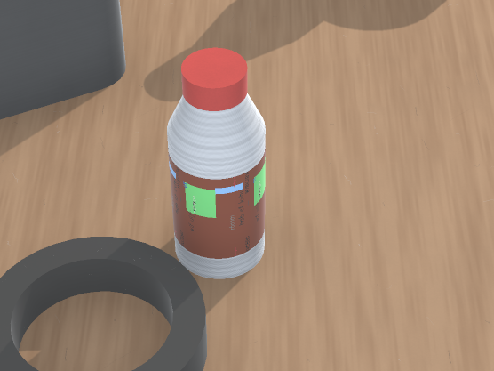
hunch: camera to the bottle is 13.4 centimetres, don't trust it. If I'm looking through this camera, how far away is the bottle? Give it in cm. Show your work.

Real span: about 4.6 cm
Edges: (169, 163), (265, 163)
Apparent span = 265 - 169 = 96 px
Focal length: about 1170 px
Distance from the camera = focal length * real span / apparent span = 1170 * 4.6 / 96 = 56.1 cm
